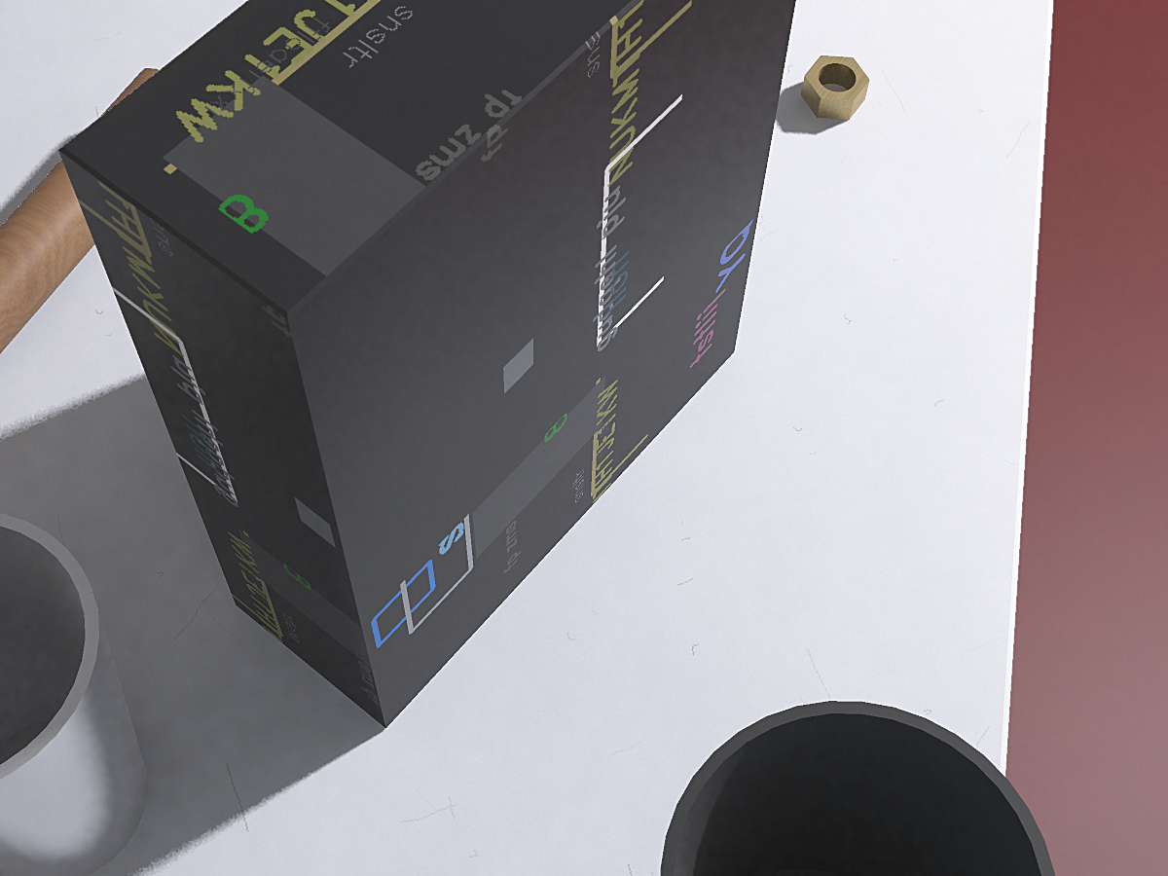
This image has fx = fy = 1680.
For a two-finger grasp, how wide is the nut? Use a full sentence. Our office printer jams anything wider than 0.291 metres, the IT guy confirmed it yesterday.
The width across the nut works out to 0.021 metres.
